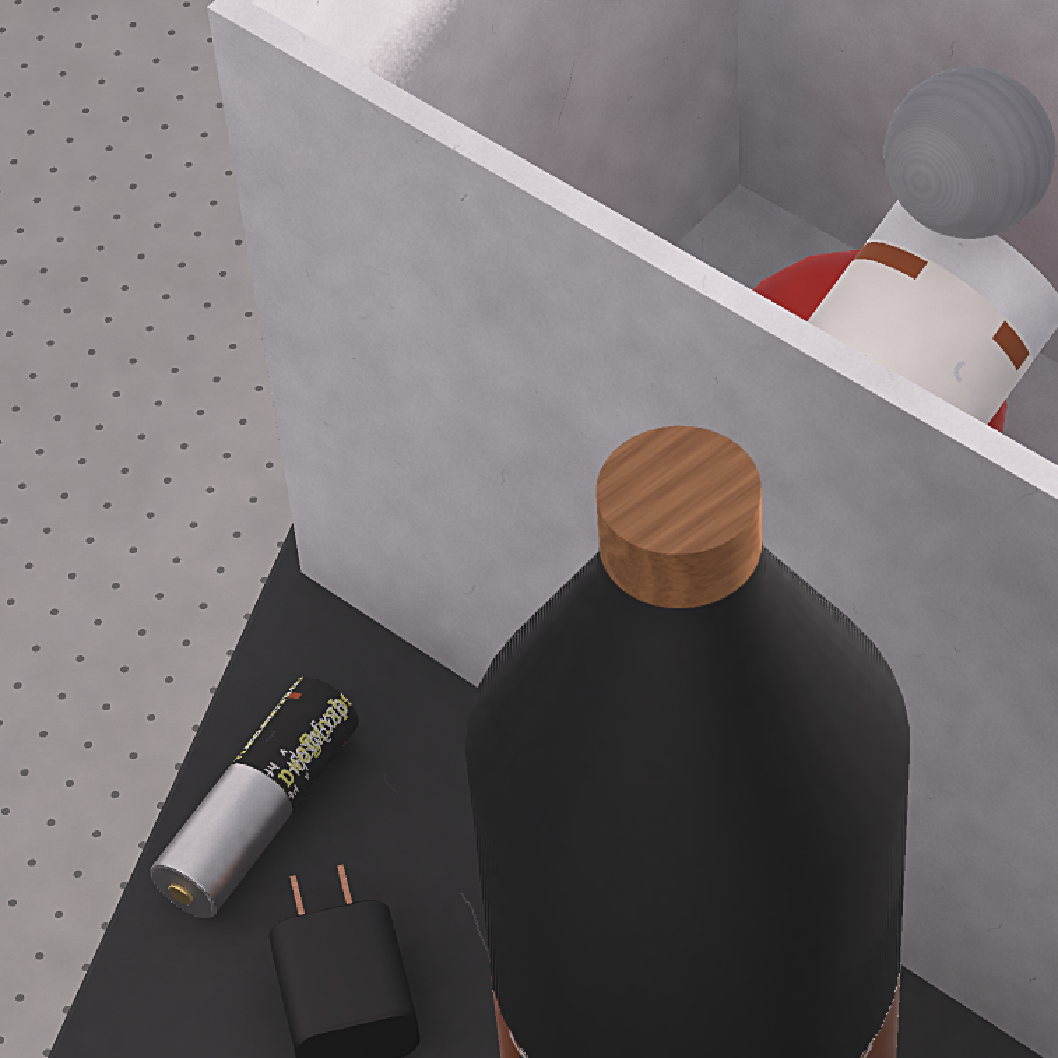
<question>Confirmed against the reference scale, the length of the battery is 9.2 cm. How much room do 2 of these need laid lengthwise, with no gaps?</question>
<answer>18.4 cm</answer>
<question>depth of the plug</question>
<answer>118.7 cm</answer>
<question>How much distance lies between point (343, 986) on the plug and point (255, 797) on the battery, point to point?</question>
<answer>8.2 cm</answer>
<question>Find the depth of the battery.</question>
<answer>123.7 cm</answer>
